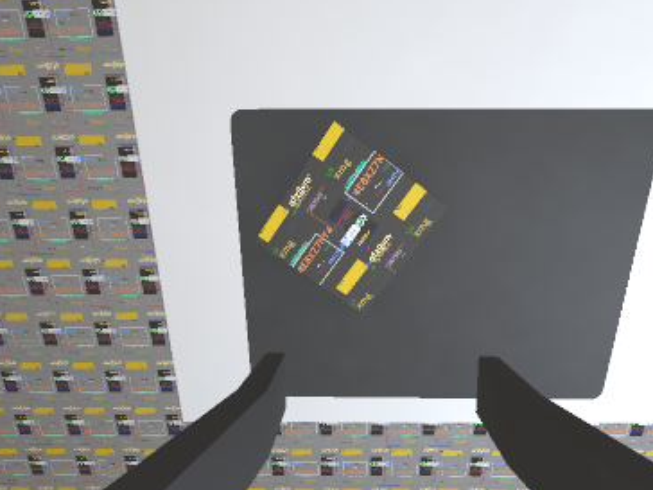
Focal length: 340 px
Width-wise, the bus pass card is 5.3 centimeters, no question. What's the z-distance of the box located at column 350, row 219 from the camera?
It's roughly 38.3 centimeters from the lens.
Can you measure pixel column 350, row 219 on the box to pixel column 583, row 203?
Around 27.6 centimeters.
